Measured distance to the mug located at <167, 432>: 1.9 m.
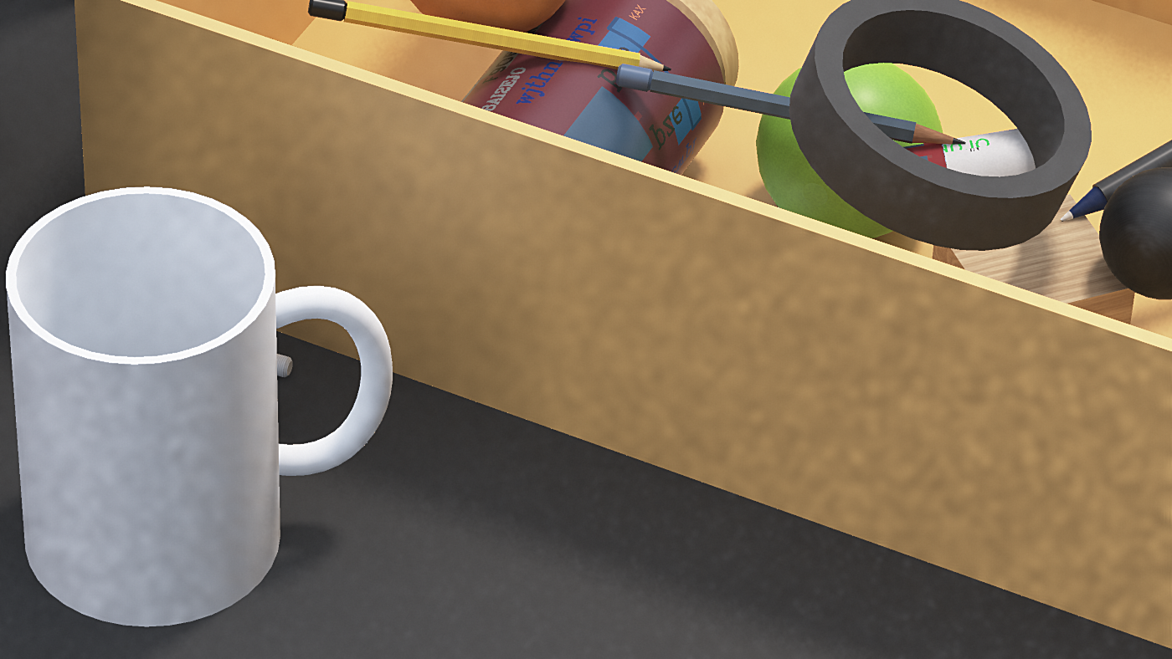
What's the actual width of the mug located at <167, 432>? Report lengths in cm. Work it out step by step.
Distance = 190.0 cm (given)
Edges: (16, 416), (390, 389)
Apparent size = √((390 − 16)² + (416 − 389)²) = 375 px
Focal length ≈ 4570 px
Real size = distance × apparent size ÷ focal length = 190.0 × 375 ÷ 4570 = 15.6 cm
